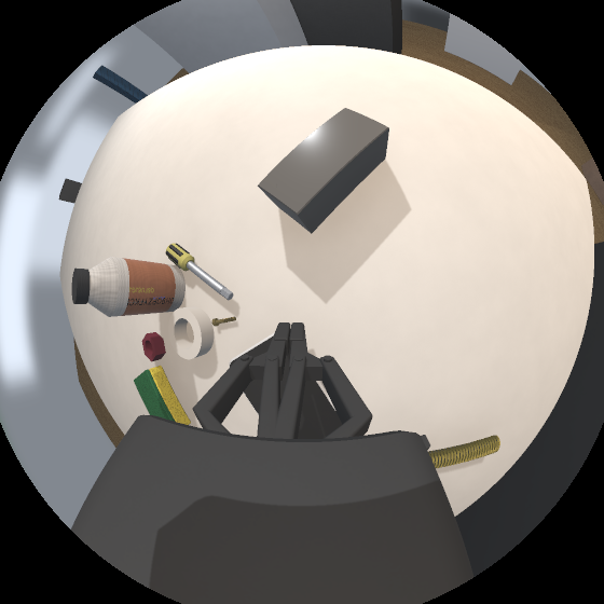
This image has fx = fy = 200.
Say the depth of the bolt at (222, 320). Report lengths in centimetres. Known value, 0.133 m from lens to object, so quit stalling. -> 13.3 cm
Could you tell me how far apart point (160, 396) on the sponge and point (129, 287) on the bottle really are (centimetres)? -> 10.9 cm
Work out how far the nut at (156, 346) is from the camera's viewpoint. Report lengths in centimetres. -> 14.9 cm
